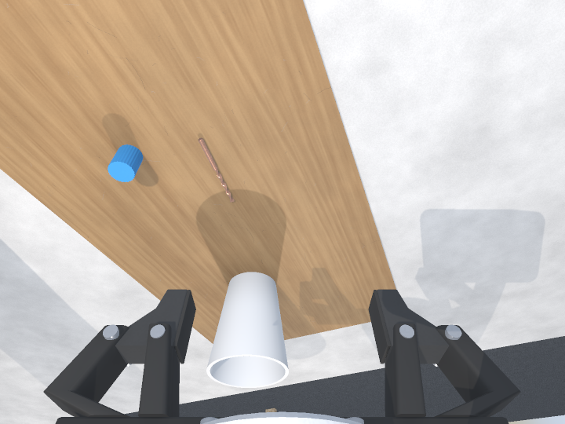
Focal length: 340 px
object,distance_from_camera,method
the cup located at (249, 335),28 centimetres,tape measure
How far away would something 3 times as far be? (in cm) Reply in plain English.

That comes to 84 centimetres.

